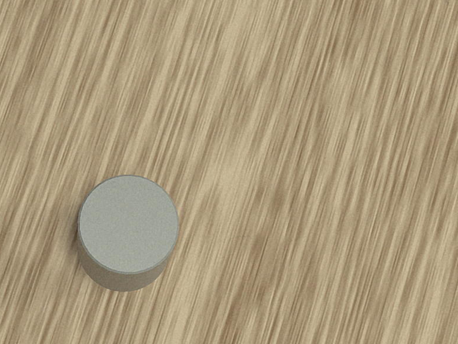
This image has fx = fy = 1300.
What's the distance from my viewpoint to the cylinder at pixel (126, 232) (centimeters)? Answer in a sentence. The depth is 40 cm.
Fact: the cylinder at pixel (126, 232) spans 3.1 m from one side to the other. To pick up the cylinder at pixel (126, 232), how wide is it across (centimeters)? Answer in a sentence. About 3.1 cm, going by the photo. Is 3.1 m a typo?
